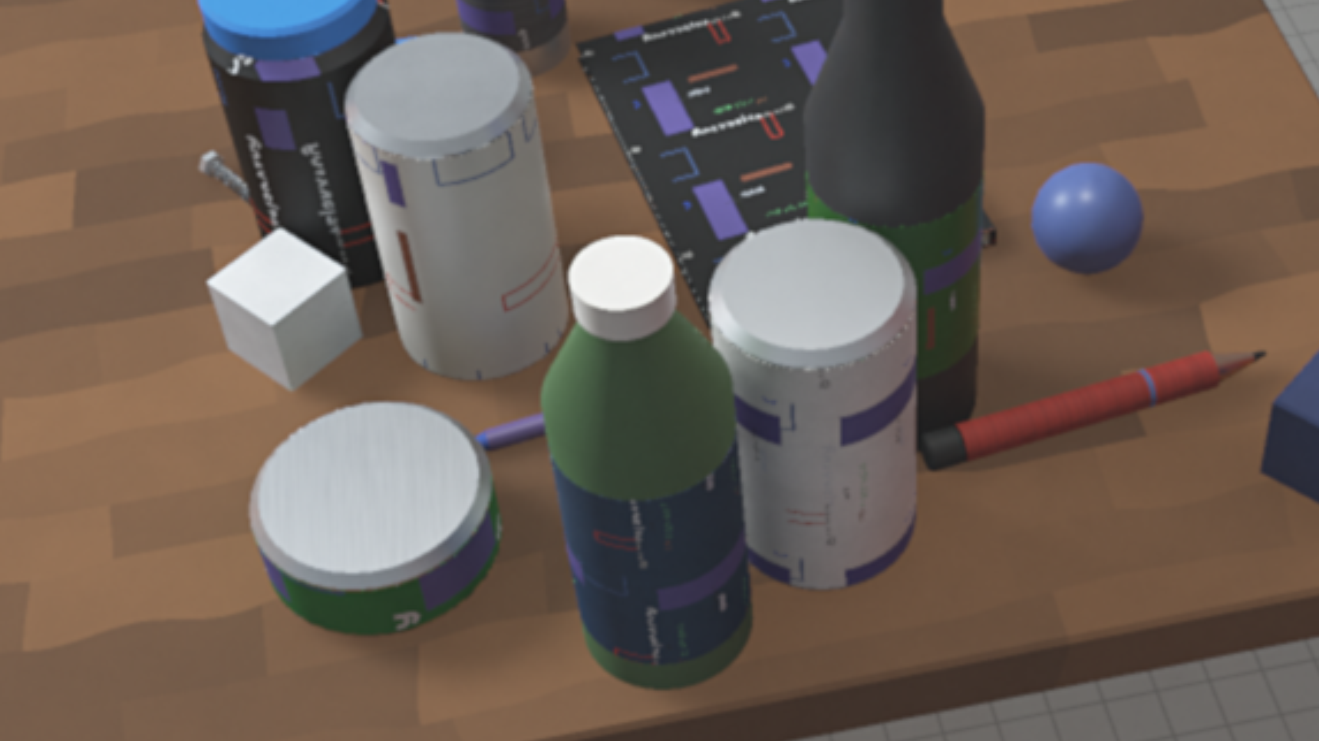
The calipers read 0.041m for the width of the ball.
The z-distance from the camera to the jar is 0.802m.
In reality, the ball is 0.041m wide.
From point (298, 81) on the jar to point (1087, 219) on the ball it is 0.292m.
